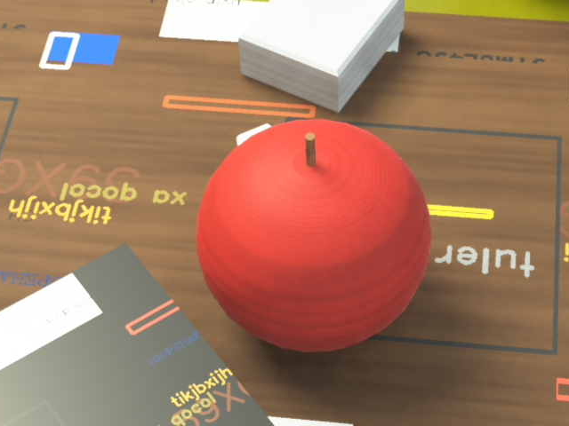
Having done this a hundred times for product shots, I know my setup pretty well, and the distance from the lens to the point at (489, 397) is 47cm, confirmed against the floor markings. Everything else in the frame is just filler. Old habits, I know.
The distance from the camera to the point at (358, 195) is 44cm.
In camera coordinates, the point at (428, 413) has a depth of 47cm.
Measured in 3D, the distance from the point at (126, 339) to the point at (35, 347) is 3cm.
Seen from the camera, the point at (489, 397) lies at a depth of 47cm.
